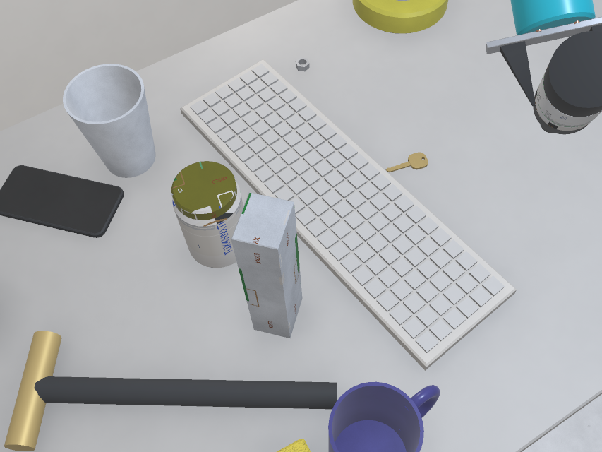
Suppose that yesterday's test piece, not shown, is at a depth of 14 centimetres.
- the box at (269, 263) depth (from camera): 54.4 centimetres
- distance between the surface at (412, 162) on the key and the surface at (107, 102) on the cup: 36 centimetres
